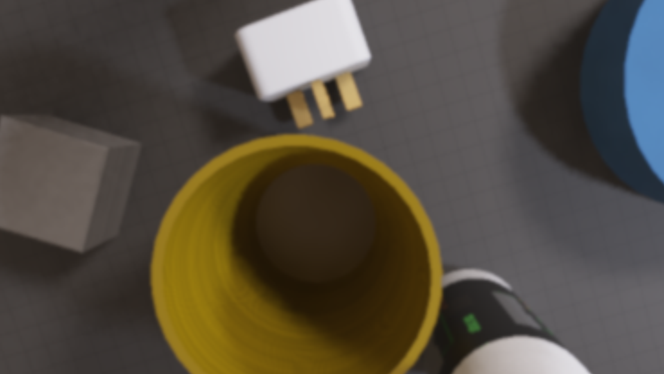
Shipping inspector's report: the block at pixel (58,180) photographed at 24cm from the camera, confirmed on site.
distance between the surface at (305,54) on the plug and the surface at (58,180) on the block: 9.9cm
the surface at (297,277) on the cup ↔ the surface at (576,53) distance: 14.6cm
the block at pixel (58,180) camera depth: 24cm
